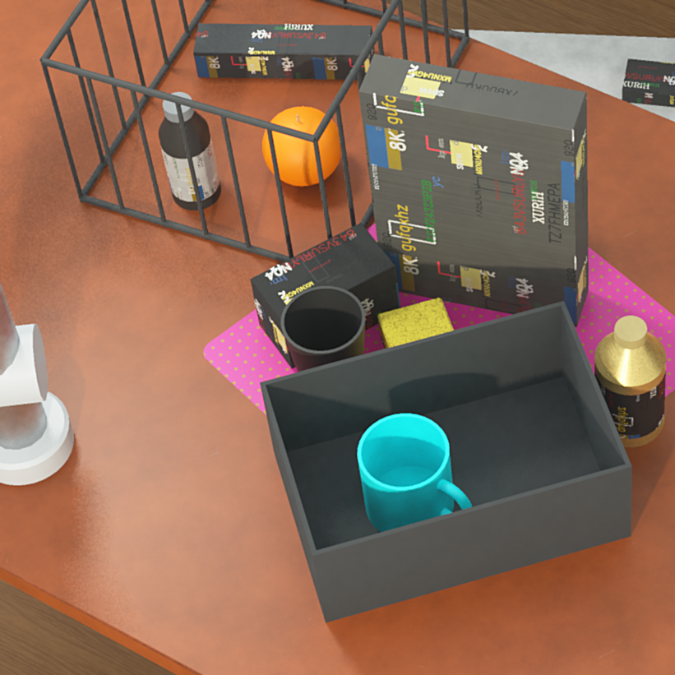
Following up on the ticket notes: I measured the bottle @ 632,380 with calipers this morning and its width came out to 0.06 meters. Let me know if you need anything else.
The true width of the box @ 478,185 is 0.2 meters.
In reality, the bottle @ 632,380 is 0.06 meters wide.
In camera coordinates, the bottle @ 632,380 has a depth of 2.06 meters.
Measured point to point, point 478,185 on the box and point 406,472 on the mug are 0.27 meters apart.
